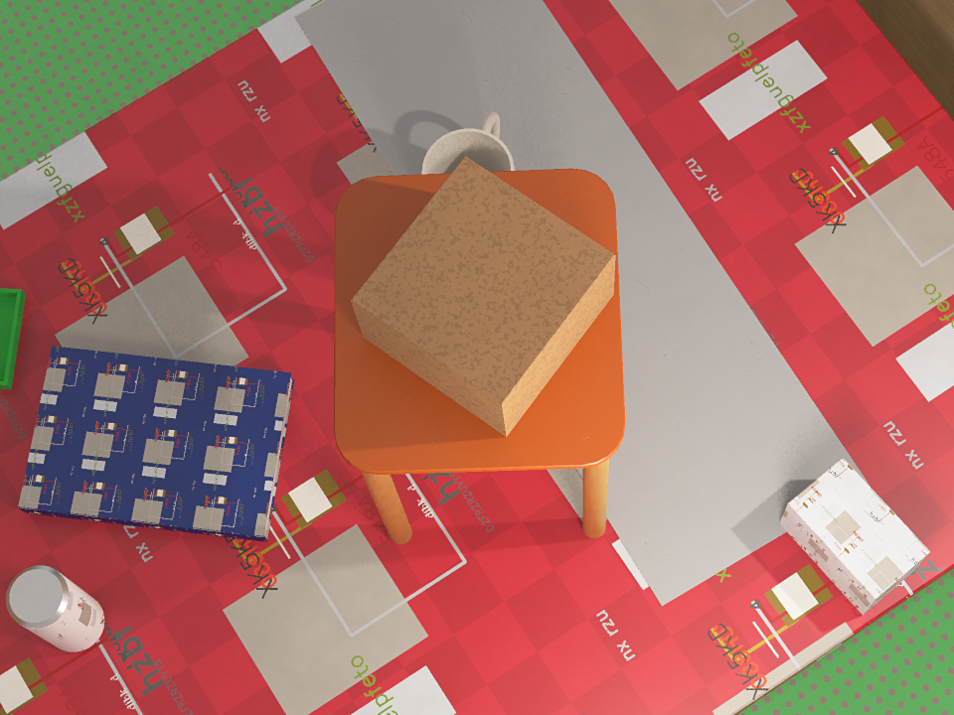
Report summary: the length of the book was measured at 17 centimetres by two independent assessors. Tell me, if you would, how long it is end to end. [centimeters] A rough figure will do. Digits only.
17

